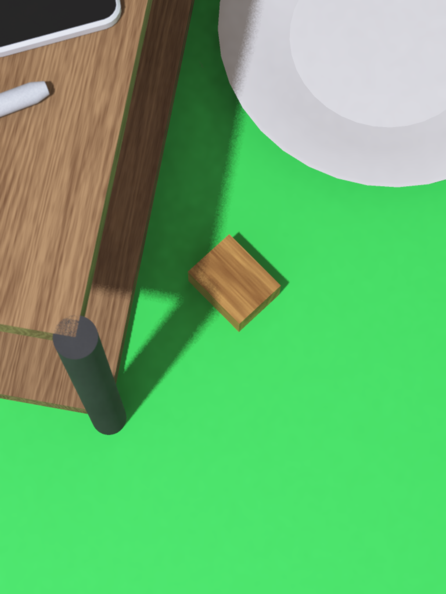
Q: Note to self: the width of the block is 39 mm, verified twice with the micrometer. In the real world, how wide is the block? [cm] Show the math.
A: Physical size = 3.9 cm, as given
So the width is 3.9 cm.
